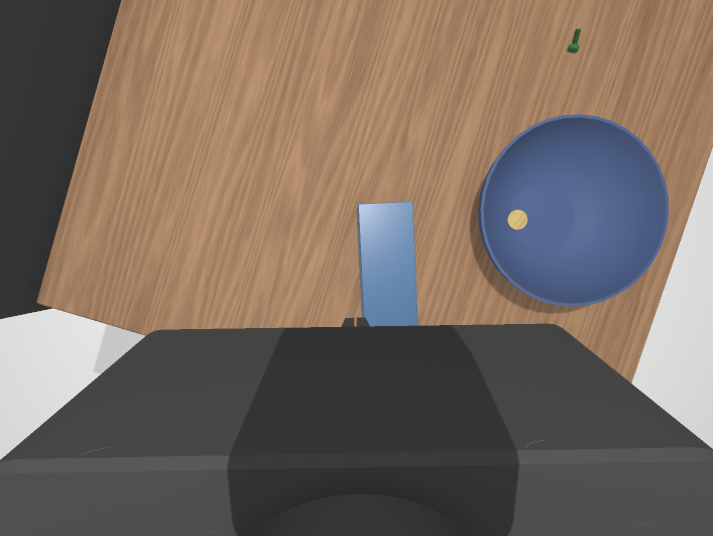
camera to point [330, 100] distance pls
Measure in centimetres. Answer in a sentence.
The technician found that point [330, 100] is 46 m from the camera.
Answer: Roughly 45.8 centimeters. The 46 m figure must have the wrong number or unit.
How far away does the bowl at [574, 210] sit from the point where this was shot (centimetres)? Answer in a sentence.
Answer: The camera is 46.7 centimeters from the bowl at [574, 210].
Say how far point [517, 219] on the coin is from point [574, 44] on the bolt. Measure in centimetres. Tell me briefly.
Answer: Close to 20.1 centimeters.
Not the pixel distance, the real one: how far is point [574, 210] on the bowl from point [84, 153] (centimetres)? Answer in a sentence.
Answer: The distance is about 55.8 centimeters.
